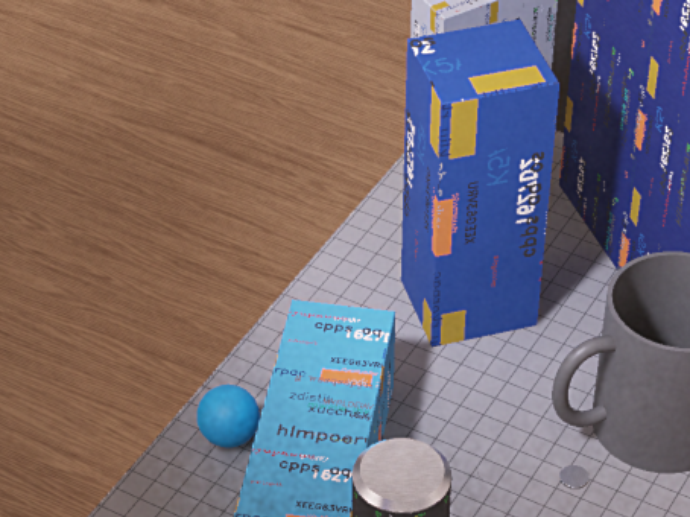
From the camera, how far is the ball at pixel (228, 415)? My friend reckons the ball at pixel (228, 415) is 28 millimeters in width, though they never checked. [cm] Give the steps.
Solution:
Real size ≈ 3.8 cm
Opposite edges: (196, 415), (259, 415)
Size in the image = 259 - 196 = 63 px
Focal length ≈ 2000 px
Distance = focal length × real size / size in the image = 2000 × 3.8 / 63 = 120.6 cm
